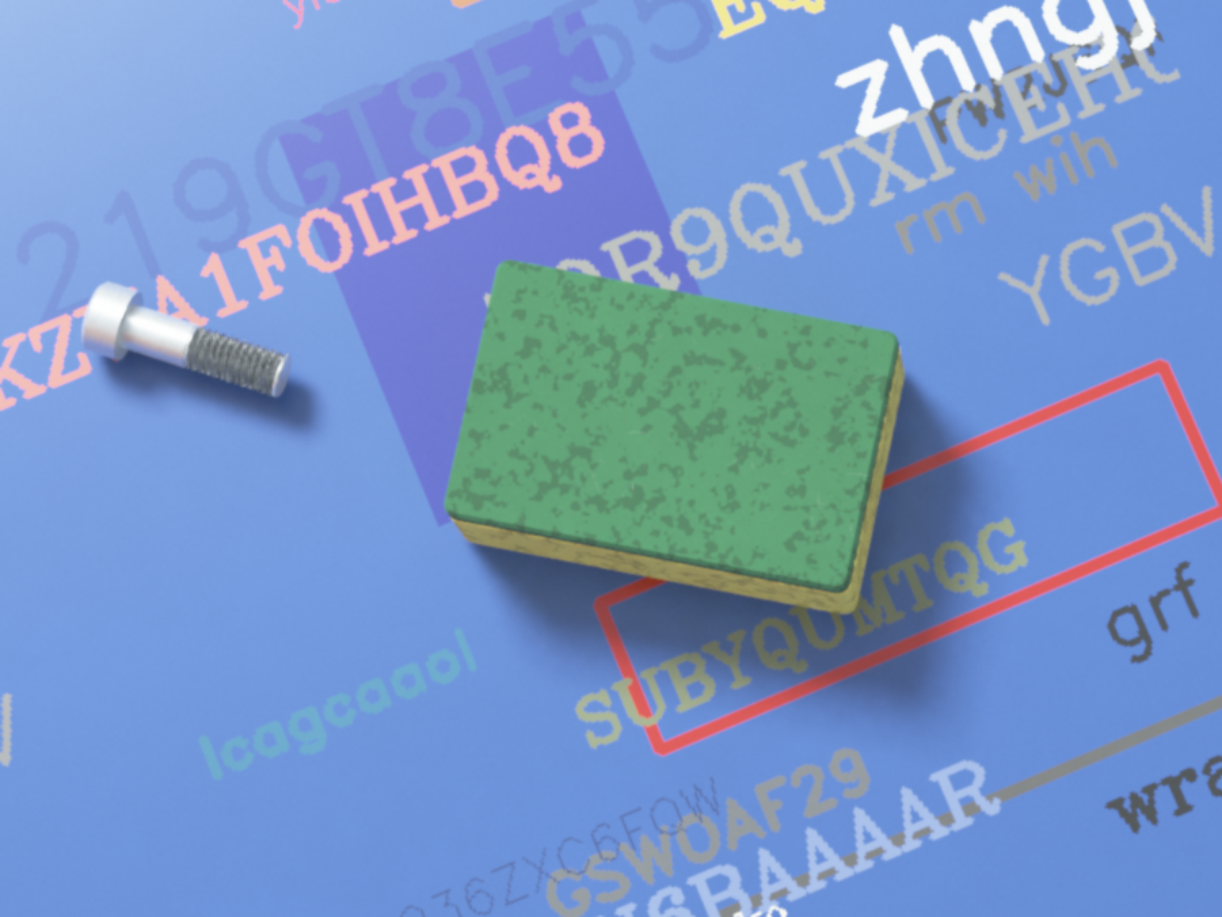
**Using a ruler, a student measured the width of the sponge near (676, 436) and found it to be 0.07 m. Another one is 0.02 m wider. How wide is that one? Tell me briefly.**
It works out to 0.09 m.

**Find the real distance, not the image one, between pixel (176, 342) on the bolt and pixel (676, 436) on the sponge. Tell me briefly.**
The distance from pixel (176, 342) on the bolt to pixel (676, 436) on the sponge is 0.13 m.

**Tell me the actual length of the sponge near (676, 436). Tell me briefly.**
The overall length of the sponge near (676, 436) works out to 0.1 m.

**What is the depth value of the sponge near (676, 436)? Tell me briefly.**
The distance between the lens and the sponge near (676, 436) is 1.22 m.

